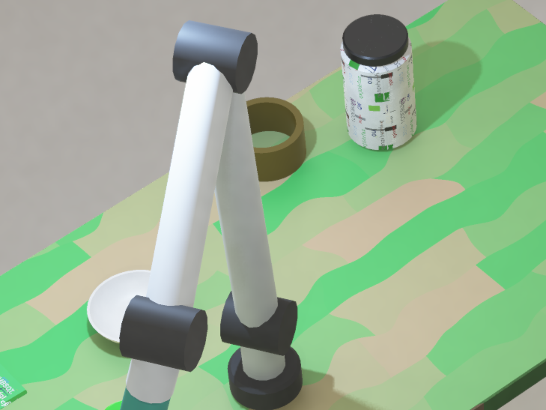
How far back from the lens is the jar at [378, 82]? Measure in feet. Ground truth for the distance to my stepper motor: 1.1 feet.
13.8

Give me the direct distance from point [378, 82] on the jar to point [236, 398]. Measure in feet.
1.4

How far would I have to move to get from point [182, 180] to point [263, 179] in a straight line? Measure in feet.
2.3

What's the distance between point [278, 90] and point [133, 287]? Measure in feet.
5

